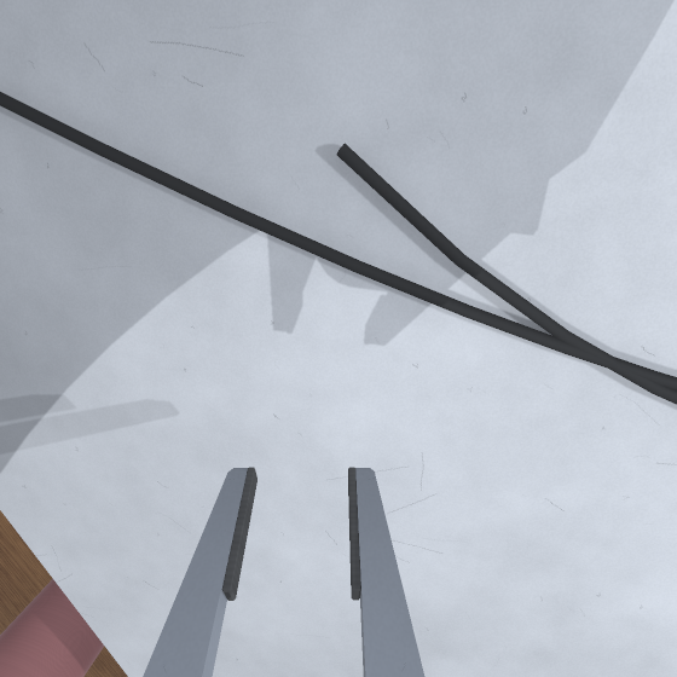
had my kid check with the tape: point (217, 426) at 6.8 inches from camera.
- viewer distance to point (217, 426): 6.8 inches
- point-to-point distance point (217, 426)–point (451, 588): 5.7 inches
